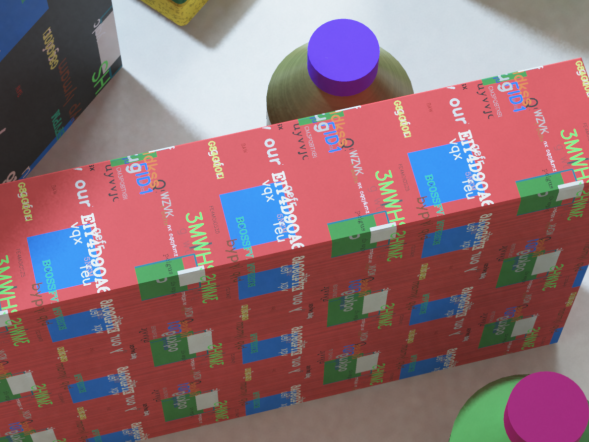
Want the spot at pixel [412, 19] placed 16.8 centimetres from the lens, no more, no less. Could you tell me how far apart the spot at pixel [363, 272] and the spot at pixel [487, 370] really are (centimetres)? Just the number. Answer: 15.9
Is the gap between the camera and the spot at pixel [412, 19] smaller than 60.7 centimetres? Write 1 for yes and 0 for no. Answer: 0
